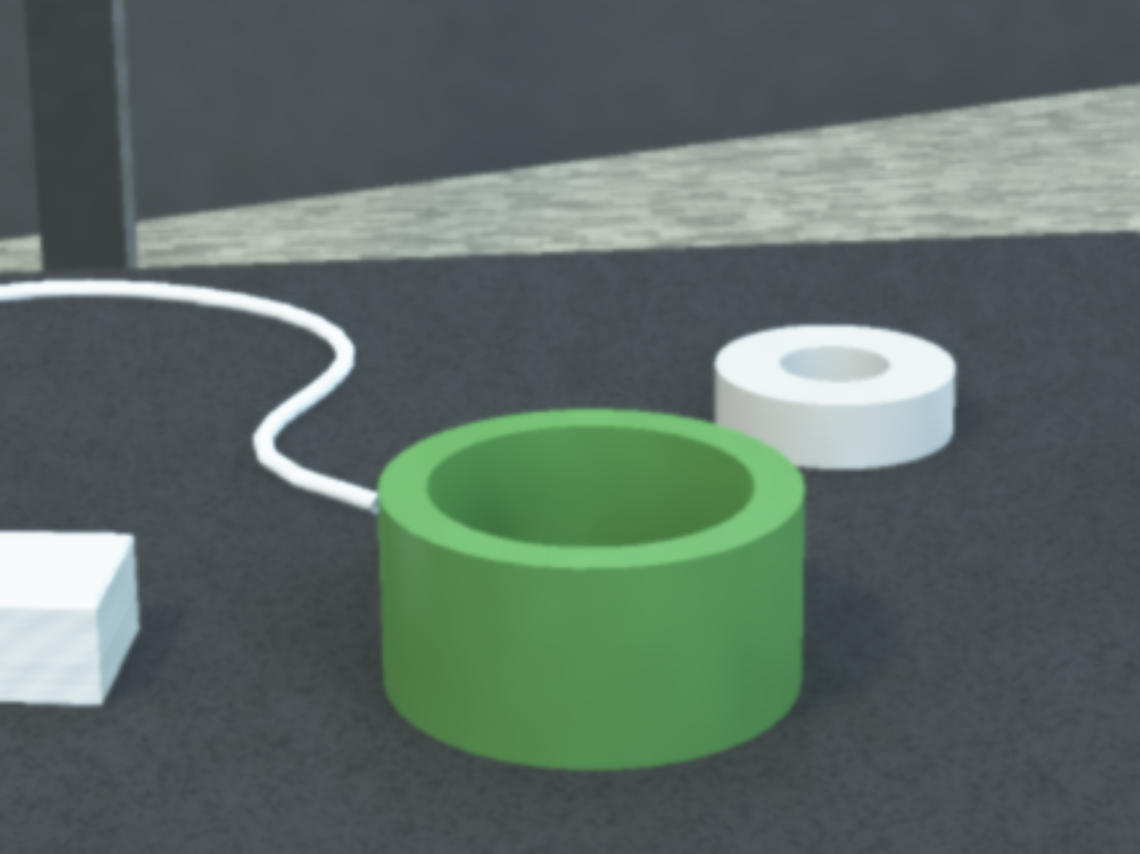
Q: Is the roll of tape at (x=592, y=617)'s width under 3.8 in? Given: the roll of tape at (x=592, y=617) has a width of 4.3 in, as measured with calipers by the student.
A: No.
